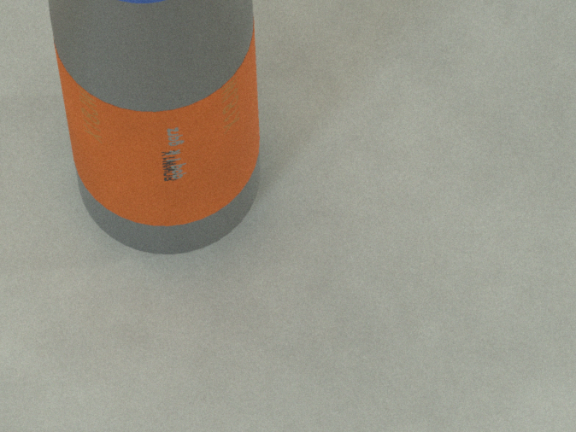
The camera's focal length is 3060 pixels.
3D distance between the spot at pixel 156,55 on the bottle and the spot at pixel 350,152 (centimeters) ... 9.9
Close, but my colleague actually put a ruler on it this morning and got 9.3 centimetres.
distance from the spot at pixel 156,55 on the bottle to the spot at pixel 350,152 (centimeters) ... 9.3
